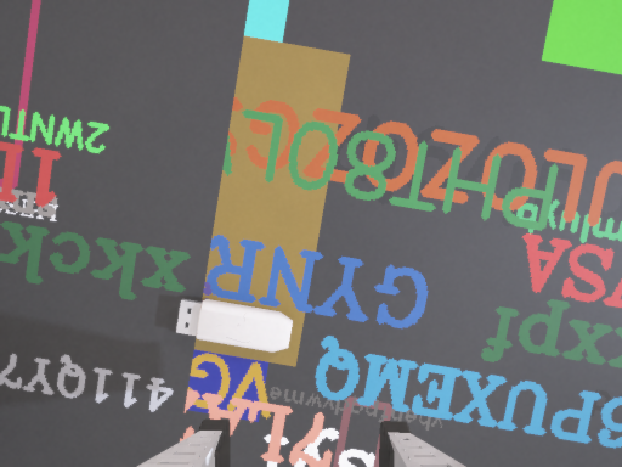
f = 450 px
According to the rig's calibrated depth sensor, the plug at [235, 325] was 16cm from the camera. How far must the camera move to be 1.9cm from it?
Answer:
14.1cm
